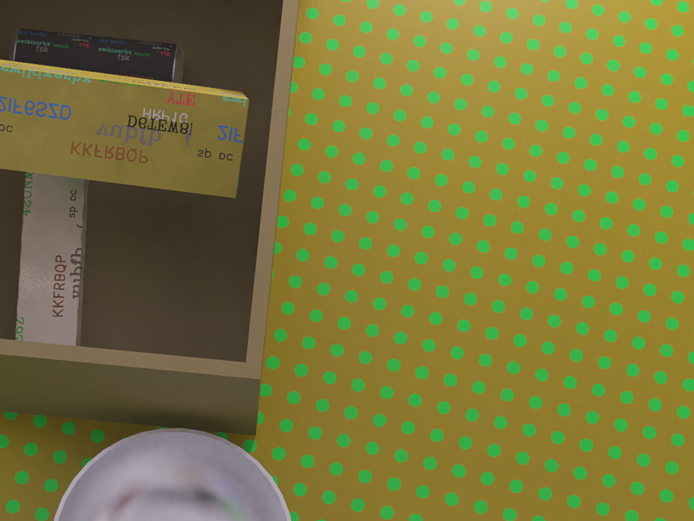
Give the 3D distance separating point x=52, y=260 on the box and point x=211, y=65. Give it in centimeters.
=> About 22 cm
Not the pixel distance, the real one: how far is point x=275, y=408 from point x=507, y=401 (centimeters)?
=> About 18 cm
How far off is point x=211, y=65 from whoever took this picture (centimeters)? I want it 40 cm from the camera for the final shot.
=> About 161 cm
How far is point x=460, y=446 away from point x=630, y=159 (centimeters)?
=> About 28 cm
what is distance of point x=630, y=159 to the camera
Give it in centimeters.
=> About 161 cm
